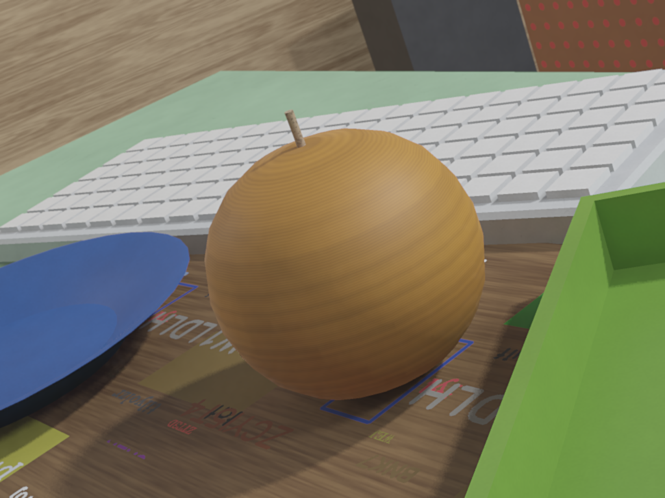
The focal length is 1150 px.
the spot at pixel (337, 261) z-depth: 11 inches.
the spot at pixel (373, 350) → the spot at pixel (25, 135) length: 113 inches.
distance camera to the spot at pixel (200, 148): 24 inches.
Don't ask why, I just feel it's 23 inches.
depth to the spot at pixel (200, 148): 24 inches.
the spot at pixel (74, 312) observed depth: 18 inches.
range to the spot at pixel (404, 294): 11 inches.
